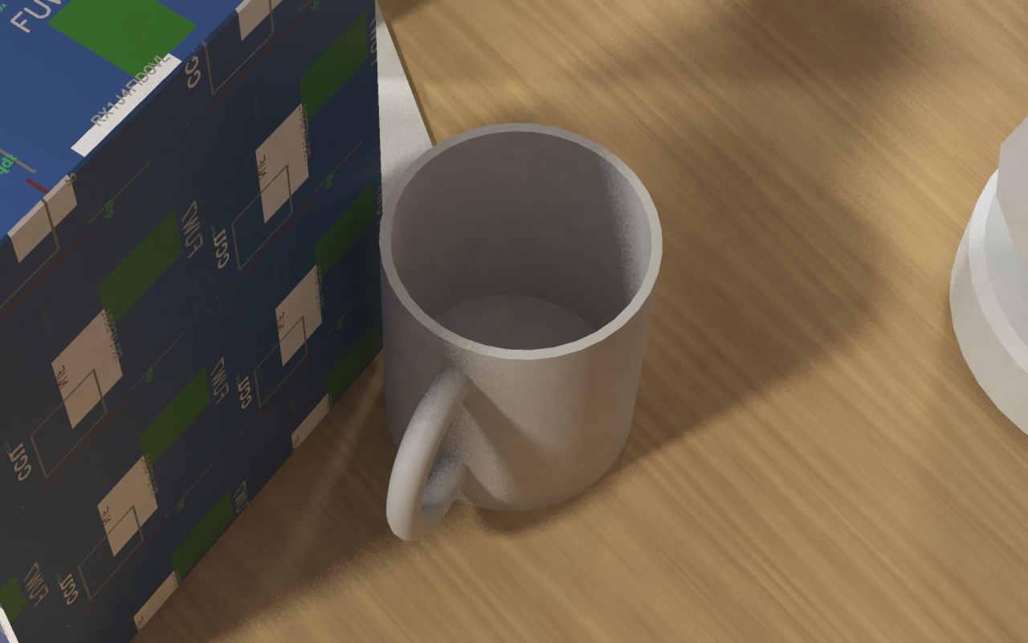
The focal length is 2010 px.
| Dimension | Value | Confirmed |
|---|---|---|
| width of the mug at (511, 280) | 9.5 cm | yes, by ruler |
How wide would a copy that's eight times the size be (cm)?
76 cm.

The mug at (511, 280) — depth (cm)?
80.9 cm.

